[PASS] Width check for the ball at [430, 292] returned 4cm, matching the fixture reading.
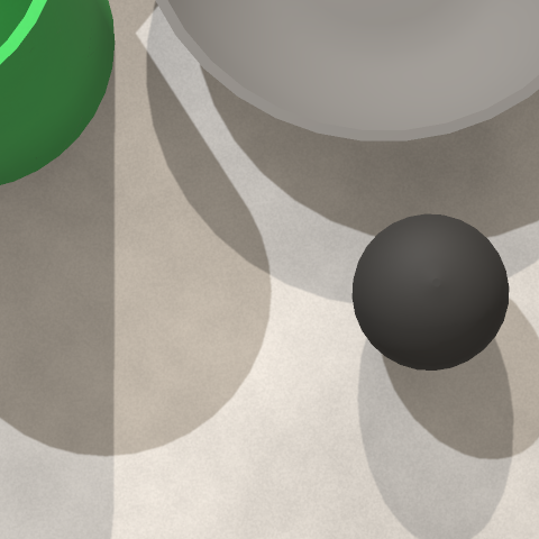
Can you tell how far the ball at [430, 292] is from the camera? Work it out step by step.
Physical span ≈ 4.0 cm (your figure)
Endpoints: (353, 291), (508, 291)
Span in pixels = 508 - 353 = 155 px
Focal length ≈ 1510 px
Distance from the camera = focal length * physical span / span in pixels = 1510 * 4.0 / 155 = 39.0 cm
